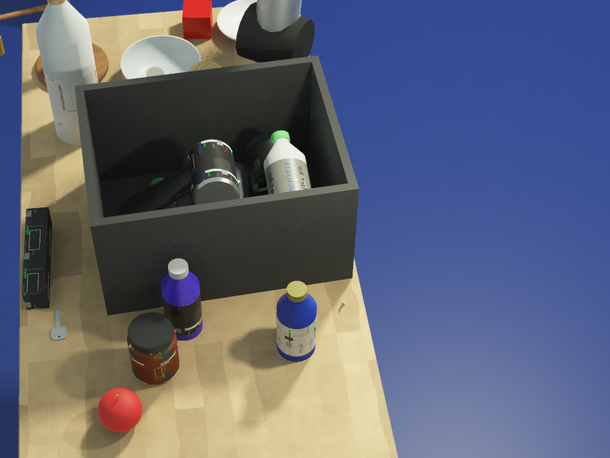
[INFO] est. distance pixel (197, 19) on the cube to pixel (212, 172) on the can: 54 cm
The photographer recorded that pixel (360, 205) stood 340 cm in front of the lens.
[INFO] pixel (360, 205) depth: 340 cm
